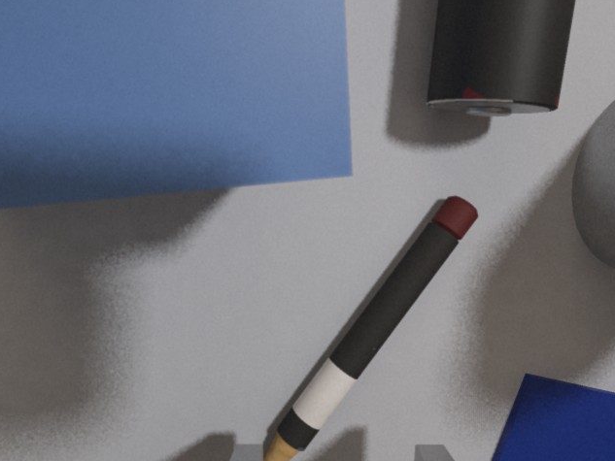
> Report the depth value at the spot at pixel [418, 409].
13.1 centimeters
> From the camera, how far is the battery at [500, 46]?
9.1 centimeters
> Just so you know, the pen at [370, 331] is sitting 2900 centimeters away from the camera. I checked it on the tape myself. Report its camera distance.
About 11.4 centimeters, going by the photo. Is 2900 centimeters a typo?
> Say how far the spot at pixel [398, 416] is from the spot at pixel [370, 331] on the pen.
3.2 centimeters
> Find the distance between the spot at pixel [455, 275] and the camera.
12.6 centimeters
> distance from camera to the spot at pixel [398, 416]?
12.9 centimeters
